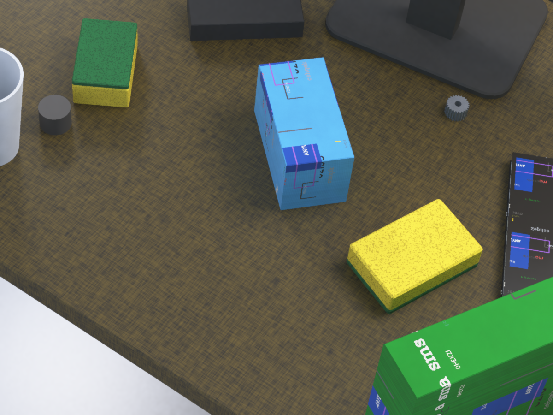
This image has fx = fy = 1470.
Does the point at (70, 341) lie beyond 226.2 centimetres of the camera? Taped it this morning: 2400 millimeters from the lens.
Yep.
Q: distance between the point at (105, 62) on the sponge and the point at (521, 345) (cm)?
62.3
